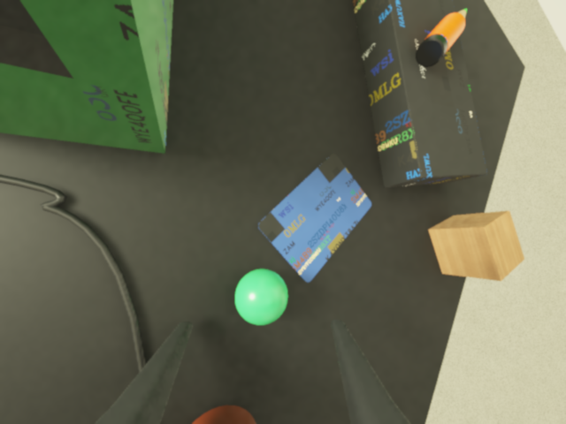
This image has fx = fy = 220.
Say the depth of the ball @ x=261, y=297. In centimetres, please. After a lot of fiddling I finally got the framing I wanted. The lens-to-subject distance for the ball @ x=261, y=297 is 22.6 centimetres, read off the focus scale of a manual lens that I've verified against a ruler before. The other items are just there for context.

The camera is 22.6 centimetres from the ball @ x=261, y=297.

